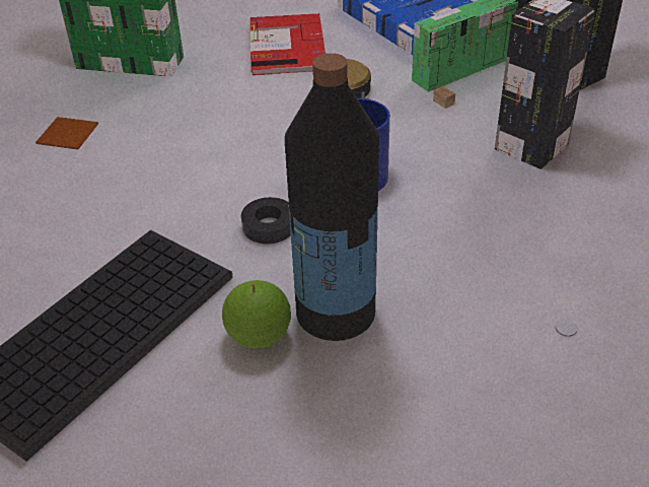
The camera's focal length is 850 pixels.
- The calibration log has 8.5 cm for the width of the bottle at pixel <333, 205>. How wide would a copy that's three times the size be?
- That would be 25.5 cm.
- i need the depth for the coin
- The coin is at a depth of 91.6 cm.
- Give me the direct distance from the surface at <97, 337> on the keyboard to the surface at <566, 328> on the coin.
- The vector from the surface at <97, 337> on the keyboard to the surface at <566, 328> on the coin has a length of 50.2 cm.
